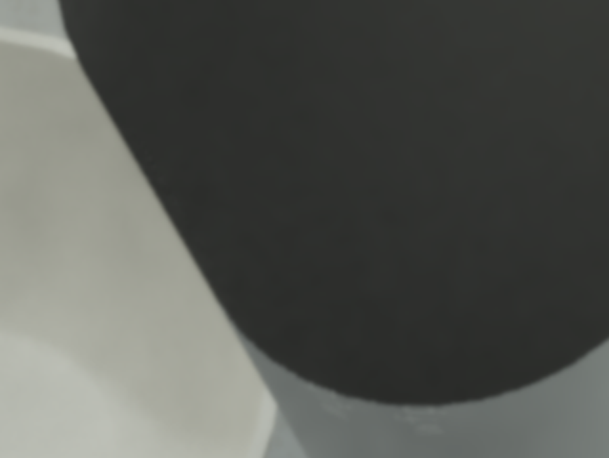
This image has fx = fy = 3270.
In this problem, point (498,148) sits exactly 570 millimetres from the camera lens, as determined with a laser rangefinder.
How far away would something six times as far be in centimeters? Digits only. 342
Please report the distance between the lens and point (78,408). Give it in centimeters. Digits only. 88.3
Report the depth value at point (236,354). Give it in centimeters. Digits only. 84.9
